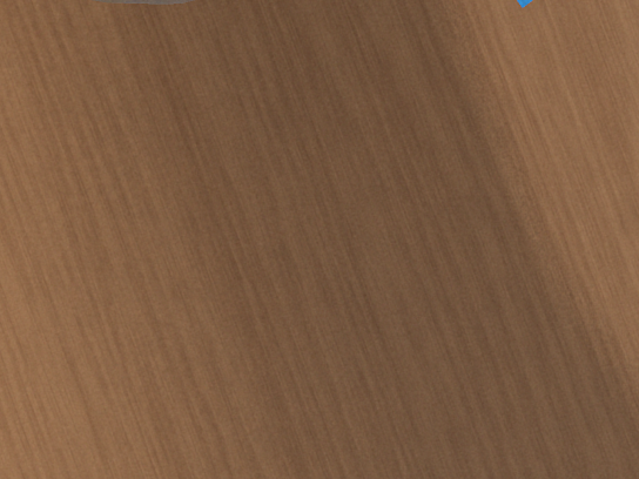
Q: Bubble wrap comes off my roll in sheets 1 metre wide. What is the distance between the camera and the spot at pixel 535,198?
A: Maybe 3.34 metres.
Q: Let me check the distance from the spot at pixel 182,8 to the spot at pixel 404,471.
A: Close to 0.25 metres.
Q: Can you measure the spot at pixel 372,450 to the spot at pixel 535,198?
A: About 0.14 metres, straight-line.
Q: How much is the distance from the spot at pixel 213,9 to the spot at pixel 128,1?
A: Estimated: 0.98 metres.
